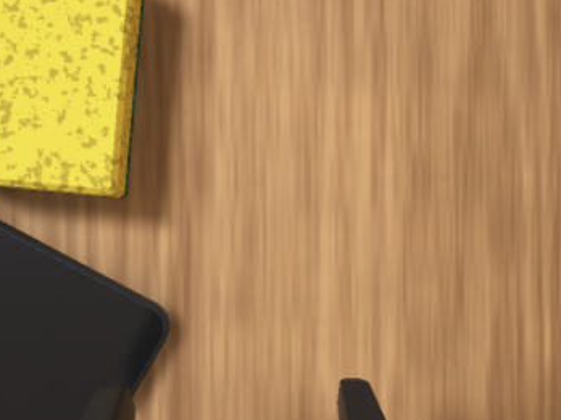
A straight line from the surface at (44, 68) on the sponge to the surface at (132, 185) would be 2.1 inches long.
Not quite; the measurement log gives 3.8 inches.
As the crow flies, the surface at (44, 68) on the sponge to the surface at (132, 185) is 3.8 inches.
